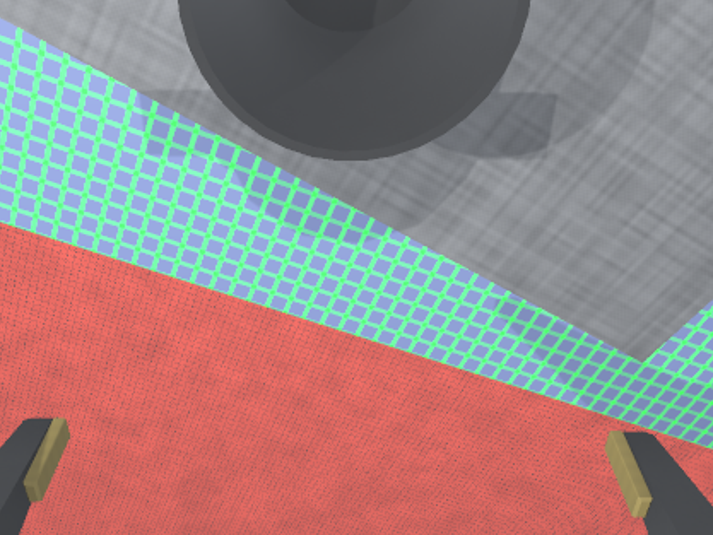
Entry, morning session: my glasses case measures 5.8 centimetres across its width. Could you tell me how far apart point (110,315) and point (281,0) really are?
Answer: 108.1 centimetres
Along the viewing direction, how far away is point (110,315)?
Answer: 122.6 centimetres
